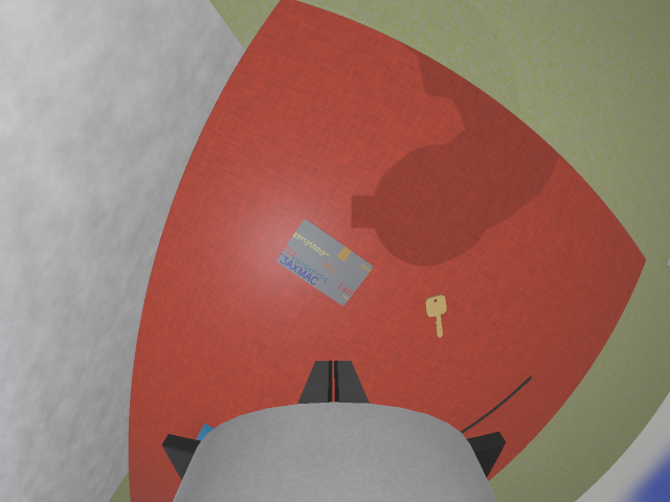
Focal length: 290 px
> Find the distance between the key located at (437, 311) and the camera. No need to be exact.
It's roughly 0.3 m from the lens.
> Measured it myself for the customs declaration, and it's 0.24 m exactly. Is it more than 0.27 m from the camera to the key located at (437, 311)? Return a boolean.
false
